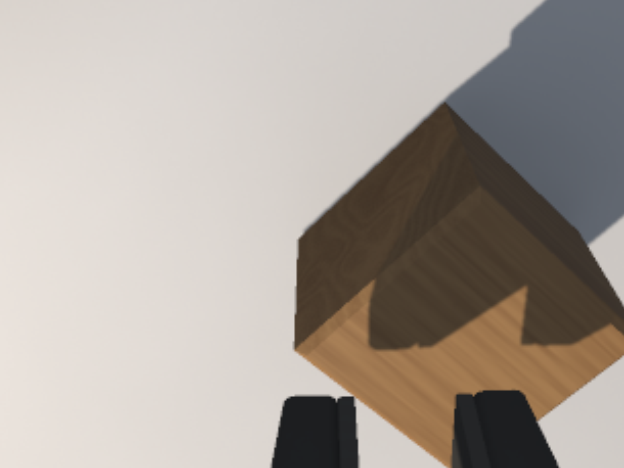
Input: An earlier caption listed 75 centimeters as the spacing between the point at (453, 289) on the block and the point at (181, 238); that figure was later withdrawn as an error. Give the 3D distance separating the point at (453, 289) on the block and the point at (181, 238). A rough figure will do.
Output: about 6 centimeters
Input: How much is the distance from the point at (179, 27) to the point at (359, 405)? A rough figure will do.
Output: about 9 centimeters
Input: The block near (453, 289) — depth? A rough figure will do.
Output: about 12 centimeters
